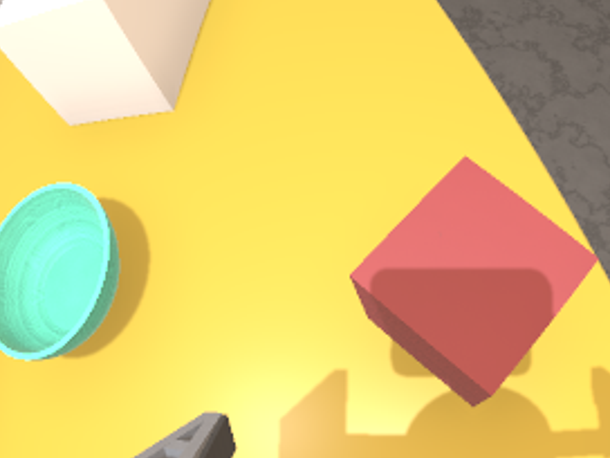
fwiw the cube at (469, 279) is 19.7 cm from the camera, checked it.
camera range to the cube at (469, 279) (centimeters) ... 19.7
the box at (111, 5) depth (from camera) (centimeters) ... 27.3
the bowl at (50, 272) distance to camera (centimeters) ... 33.1
